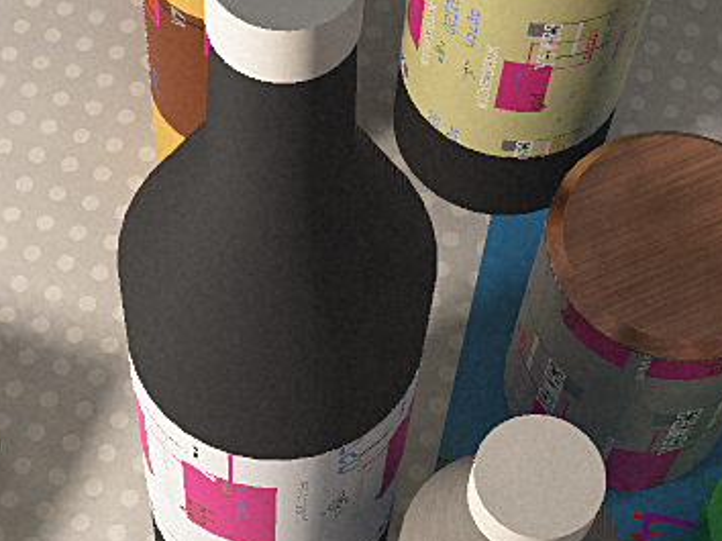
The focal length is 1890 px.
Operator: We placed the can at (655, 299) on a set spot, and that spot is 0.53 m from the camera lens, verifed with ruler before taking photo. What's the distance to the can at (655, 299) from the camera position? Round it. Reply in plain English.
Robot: Depth: 0.53 m.
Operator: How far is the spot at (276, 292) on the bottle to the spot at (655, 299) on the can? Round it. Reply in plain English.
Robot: It comes to 0.16 m.
